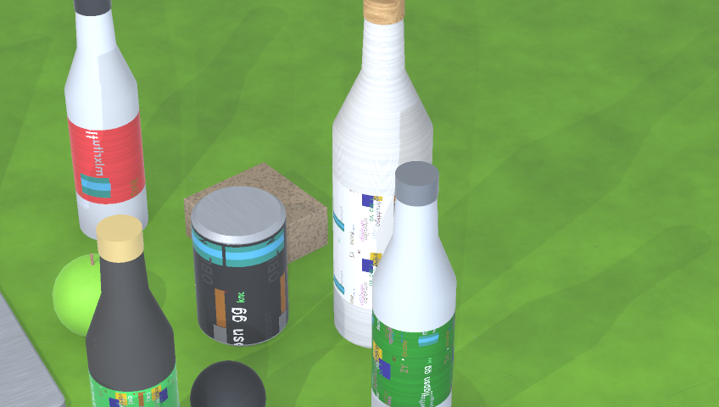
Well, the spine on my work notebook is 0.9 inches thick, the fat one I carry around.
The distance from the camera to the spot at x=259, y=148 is 64.8 inches.
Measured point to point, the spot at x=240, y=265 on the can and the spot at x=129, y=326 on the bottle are 7.7 inches apart.
